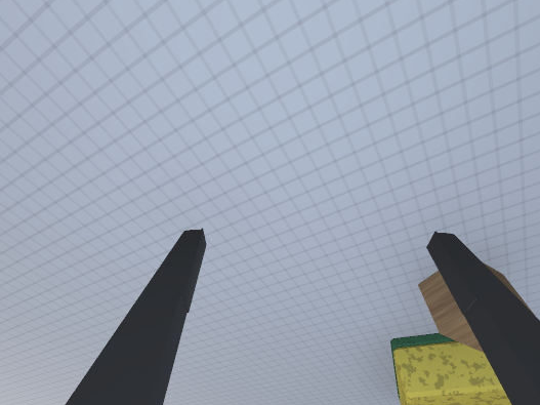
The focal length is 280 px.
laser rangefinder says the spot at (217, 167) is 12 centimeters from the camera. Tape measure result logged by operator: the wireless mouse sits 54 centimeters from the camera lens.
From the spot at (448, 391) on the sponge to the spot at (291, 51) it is 19.8 centimeters.
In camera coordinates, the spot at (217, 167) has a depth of 12 centimeters.
